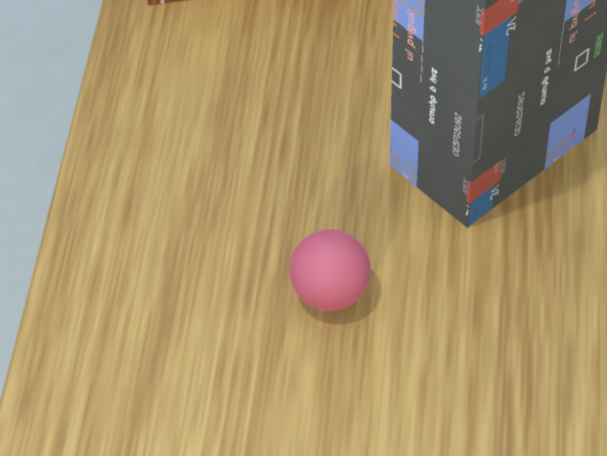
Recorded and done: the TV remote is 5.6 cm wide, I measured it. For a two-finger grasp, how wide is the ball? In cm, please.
Something like 3.8 cm.
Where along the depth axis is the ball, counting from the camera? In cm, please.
Somewhere near 83.2 cm.
